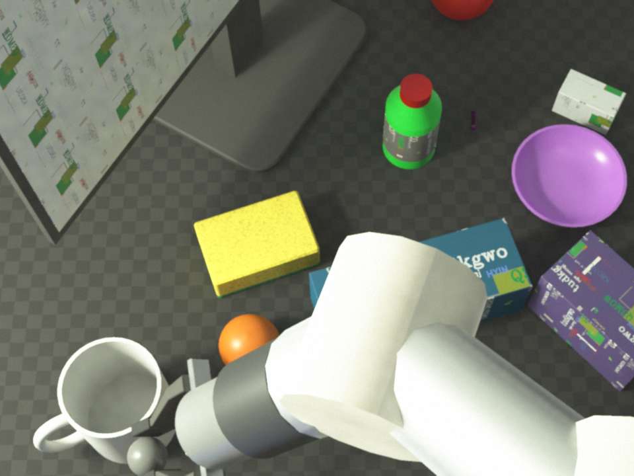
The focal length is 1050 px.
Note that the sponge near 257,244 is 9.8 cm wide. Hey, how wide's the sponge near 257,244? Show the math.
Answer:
Real size: about 9.8 cm (from the question)
Answer: 9.8 cm
